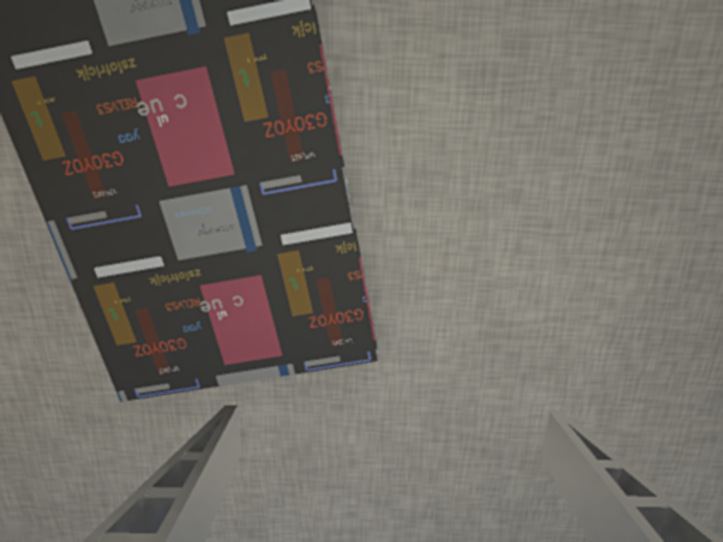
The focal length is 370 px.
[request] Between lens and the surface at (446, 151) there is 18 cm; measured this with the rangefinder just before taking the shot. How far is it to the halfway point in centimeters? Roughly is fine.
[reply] 9 cm
